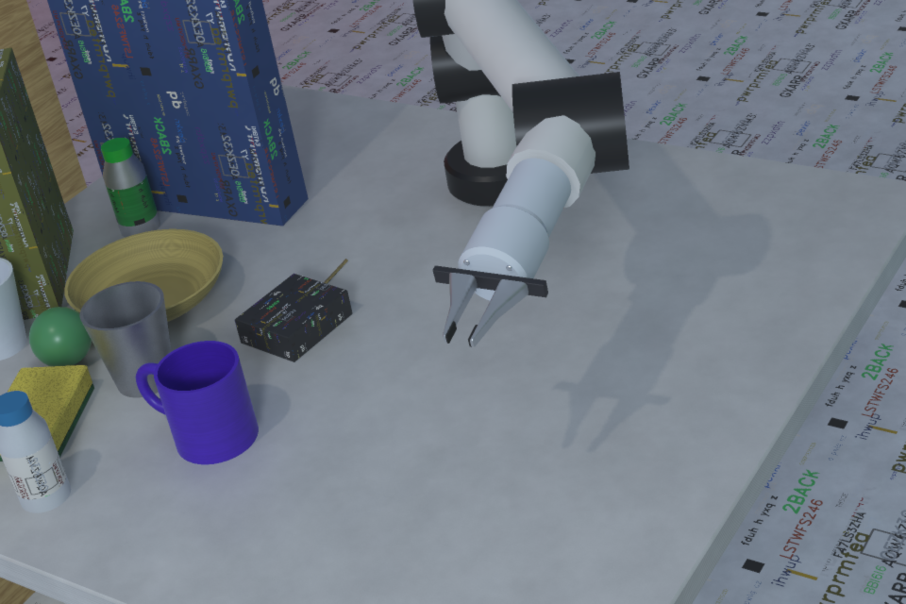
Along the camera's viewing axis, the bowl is 1.56 m out.
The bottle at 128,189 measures 0.04 m across.
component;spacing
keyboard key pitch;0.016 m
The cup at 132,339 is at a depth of 1.35 m.
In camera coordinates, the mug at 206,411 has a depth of 1.27 m.
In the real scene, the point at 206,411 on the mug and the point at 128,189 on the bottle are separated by 0.41 m, point to point.
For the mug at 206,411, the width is 0.07 m.
